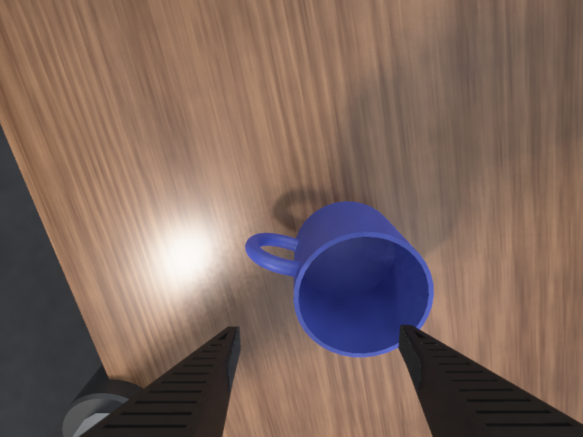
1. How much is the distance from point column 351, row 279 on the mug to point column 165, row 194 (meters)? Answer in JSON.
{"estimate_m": 0.167}
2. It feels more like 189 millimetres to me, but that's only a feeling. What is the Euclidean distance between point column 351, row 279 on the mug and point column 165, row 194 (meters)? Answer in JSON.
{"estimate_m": 0.167}
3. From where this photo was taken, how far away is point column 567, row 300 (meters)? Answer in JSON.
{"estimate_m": 0.293}
